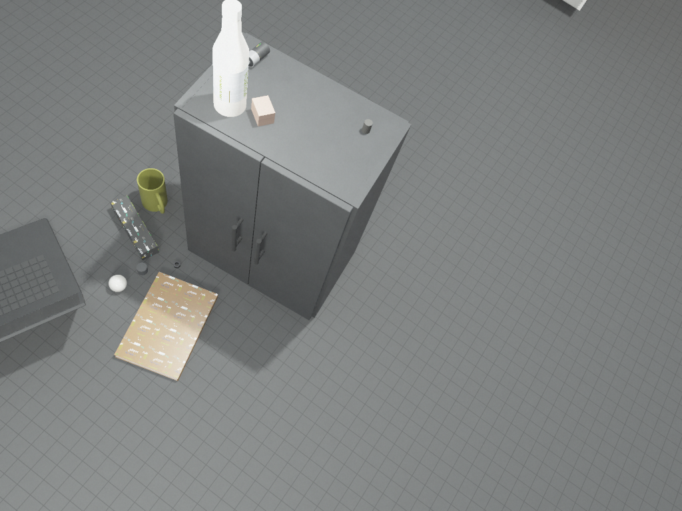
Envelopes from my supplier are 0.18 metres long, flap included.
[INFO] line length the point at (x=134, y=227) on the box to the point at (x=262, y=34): 0.816 metres
